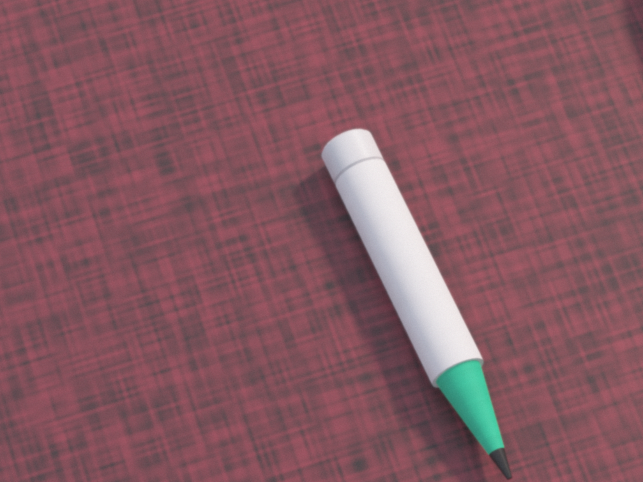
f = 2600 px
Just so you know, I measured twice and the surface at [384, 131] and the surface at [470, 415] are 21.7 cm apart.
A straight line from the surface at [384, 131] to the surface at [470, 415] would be 21.7 cm long.
